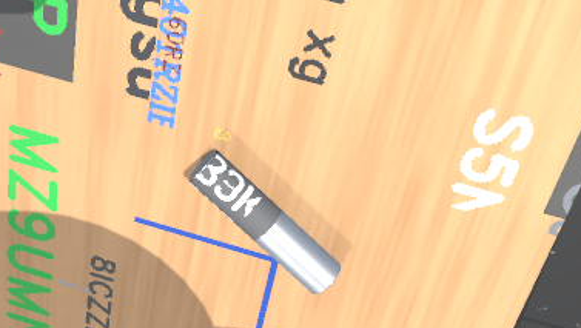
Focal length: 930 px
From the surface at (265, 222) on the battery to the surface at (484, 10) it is 2.8 inches.
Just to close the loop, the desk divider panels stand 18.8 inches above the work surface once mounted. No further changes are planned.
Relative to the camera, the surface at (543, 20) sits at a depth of 7.9 inches.
